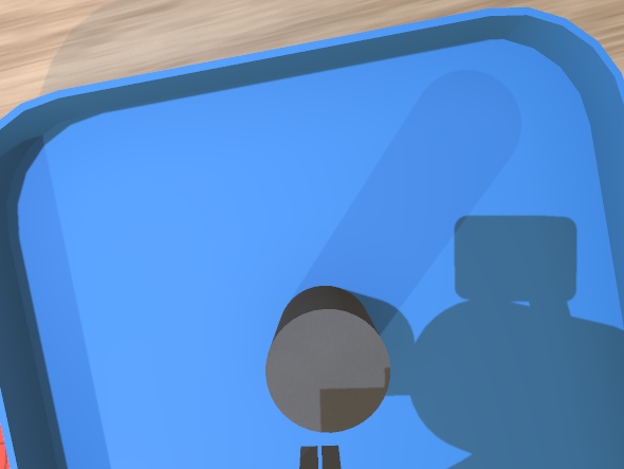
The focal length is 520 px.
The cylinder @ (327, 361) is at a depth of 19.6 cm.
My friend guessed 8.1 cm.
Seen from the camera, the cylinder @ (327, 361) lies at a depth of 19.6 cm.
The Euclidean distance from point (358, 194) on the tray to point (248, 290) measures 7.4 cm.
